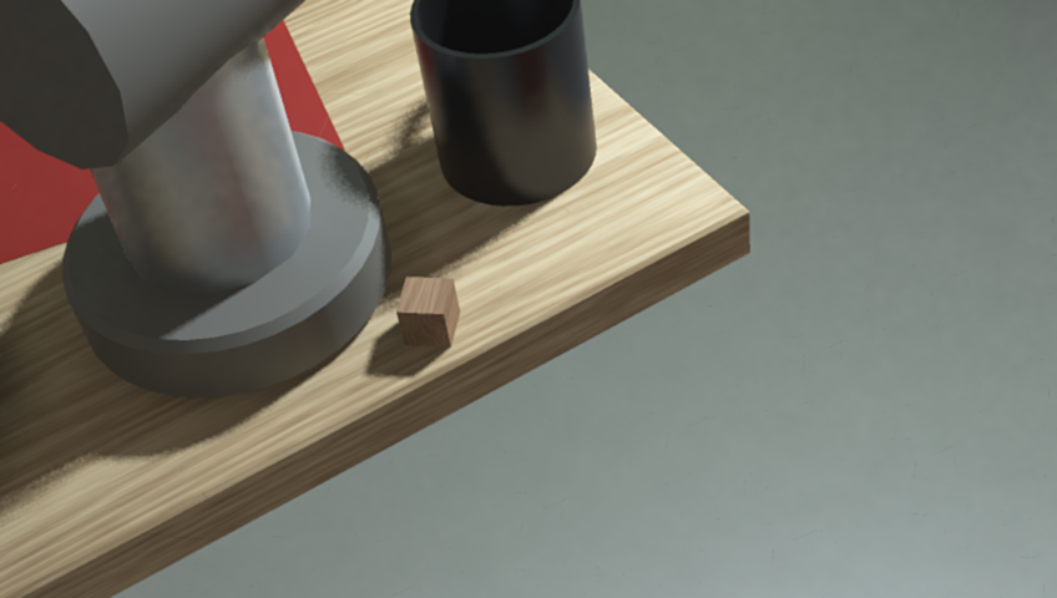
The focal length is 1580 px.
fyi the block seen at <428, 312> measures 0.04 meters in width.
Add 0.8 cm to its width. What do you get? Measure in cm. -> 4.8 cm
